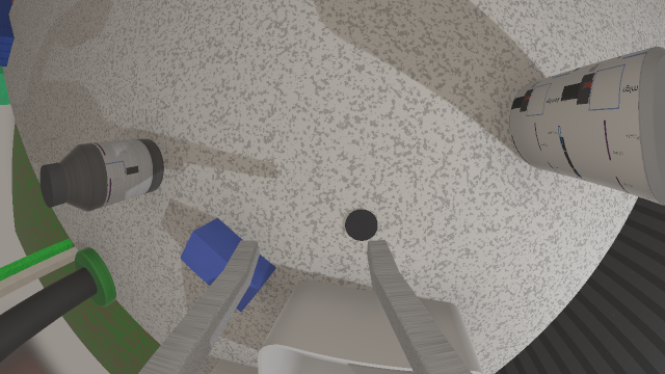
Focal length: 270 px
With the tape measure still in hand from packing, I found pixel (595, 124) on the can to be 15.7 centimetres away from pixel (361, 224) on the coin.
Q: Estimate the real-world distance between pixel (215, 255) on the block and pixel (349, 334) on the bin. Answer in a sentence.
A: I get 10.7 centimetres.
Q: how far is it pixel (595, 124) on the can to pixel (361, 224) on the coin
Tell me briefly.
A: Straight line: 15.7 centimetres.
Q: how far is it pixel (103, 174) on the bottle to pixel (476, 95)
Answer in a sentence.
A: I get 27.1 centimetres.
